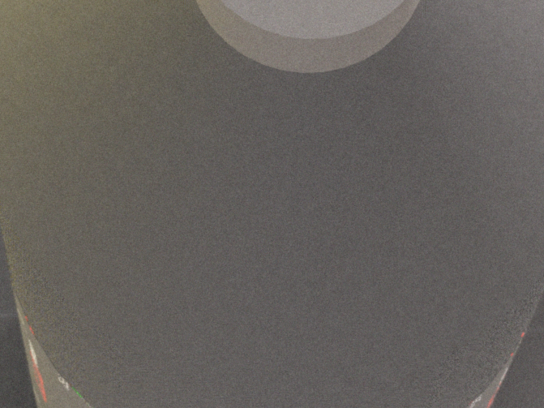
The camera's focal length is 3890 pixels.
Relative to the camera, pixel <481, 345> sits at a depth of 551 mm.
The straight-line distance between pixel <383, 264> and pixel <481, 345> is 39 mm.
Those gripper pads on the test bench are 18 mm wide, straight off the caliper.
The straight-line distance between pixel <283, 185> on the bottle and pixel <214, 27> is 30 mm.
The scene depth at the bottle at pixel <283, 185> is 501 mm.
